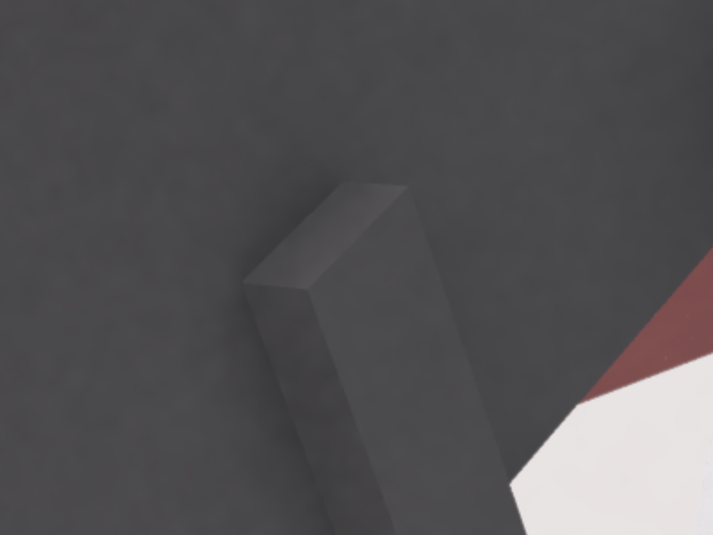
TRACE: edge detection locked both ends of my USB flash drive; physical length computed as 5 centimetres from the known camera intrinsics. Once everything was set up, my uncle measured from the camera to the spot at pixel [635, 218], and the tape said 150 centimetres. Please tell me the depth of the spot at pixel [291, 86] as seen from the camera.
The camera is 129 centimetres from the spot at pixel [291, 86].

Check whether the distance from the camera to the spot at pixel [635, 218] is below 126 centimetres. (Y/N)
N

